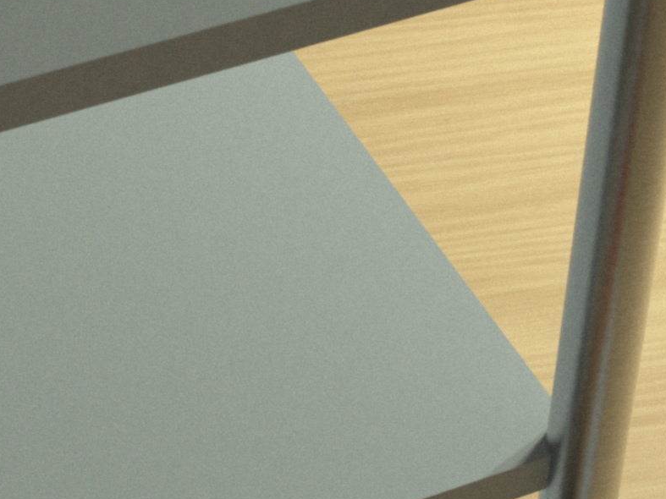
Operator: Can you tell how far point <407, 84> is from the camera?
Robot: about 116.3 cm
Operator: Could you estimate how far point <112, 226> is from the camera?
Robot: about 67.1 cm
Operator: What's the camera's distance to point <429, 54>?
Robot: about 117.7 cm
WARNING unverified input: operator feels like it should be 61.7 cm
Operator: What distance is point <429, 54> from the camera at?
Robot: about 117.7 cm
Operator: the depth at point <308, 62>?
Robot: about 117 cm
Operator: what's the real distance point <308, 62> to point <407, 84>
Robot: about 4 cm
